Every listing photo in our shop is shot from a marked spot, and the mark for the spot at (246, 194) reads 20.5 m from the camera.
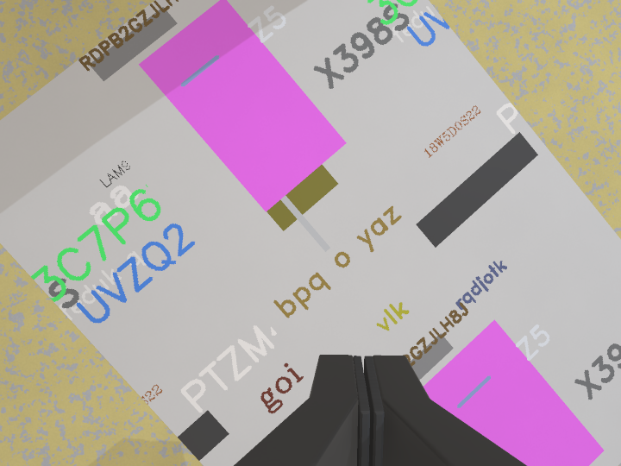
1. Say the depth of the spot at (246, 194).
20.5 m can't be right. It looks like about 20.5 cm.
